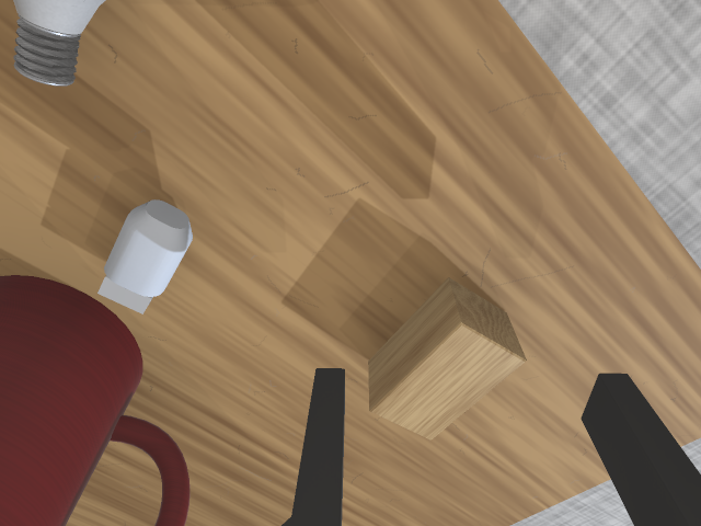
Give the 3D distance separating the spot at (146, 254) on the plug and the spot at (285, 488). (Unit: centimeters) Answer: The distance is about 15.5 cm.
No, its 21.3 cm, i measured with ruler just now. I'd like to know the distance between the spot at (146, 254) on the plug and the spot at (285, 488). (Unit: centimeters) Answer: Straight line: 21.3 cm.
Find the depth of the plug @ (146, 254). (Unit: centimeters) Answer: 20.7 cm from the camera.
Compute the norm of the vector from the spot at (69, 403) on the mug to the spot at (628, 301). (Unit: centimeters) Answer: It comes to 27.3 cm.
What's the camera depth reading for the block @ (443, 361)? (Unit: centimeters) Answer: 21.9 cm.
